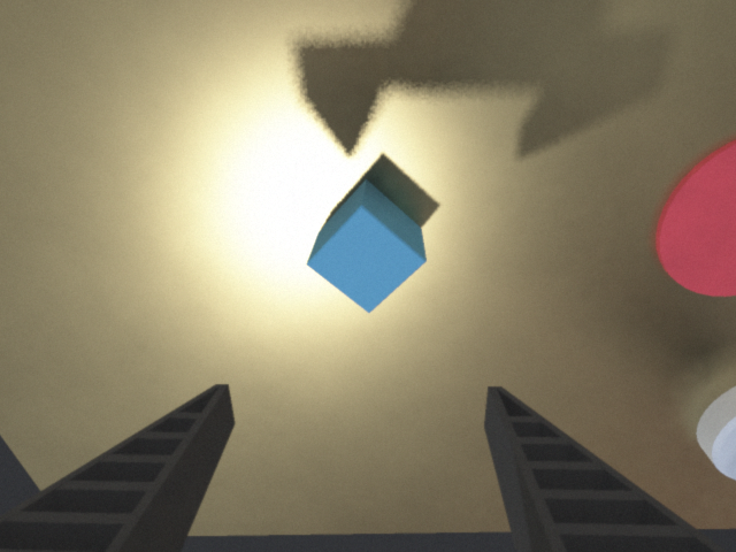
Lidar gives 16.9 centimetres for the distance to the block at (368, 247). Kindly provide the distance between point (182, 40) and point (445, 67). ~10.3 centimetres
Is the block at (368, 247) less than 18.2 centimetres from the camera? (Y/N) Y
